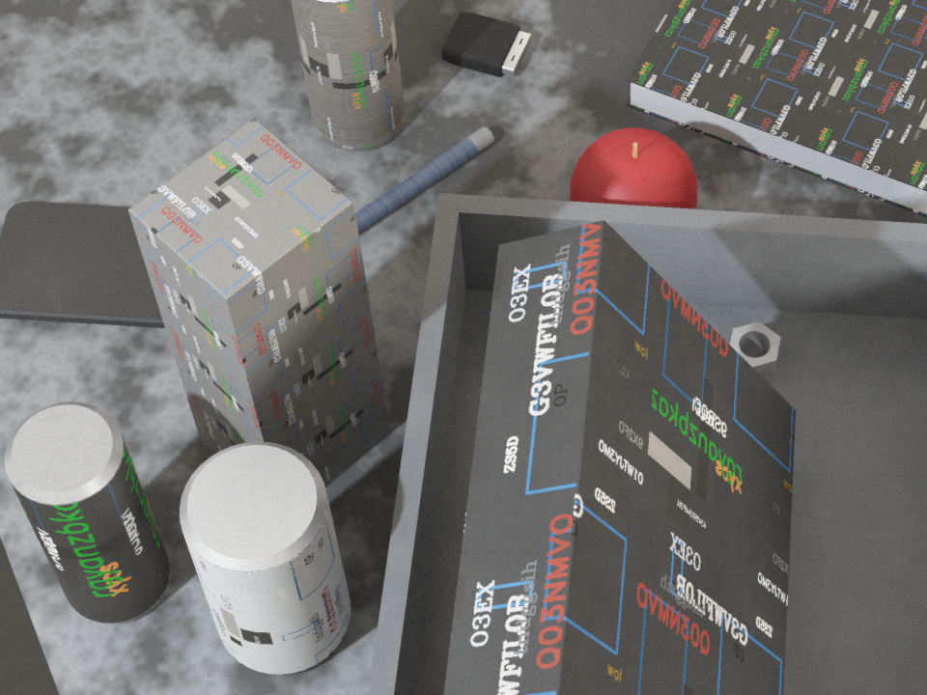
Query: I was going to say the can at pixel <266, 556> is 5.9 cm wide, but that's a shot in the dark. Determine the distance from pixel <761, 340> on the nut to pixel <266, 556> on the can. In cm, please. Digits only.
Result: 31.8
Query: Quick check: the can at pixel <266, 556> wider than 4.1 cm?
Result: Yes.
